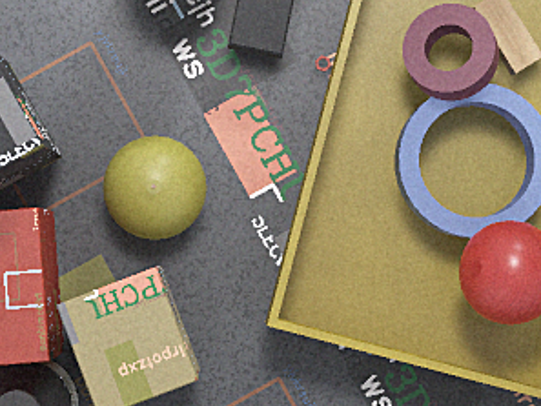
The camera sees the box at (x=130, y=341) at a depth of 1.65 m.
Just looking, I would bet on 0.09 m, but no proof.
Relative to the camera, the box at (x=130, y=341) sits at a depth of 1.65 m.
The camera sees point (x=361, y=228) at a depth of 1.84 m.
